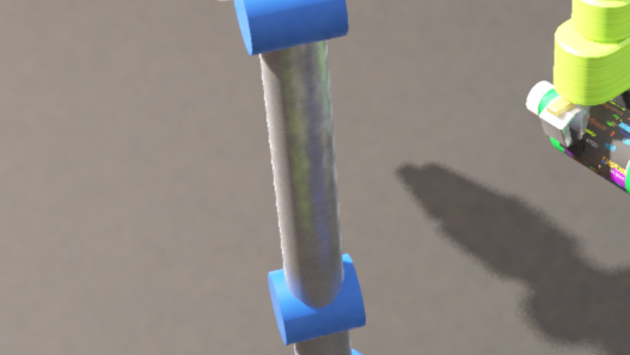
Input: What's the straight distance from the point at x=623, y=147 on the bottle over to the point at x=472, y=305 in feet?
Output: 0.9ft
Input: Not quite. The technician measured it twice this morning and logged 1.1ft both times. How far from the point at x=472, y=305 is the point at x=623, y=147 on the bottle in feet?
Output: 1.1ft
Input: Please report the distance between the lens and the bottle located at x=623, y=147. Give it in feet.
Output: 6.2ft
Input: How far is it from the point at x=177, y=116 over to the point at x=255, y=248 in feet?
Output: 0.9ft
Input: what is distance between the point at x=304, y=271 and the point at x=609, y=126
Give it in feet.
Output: 1.1ft
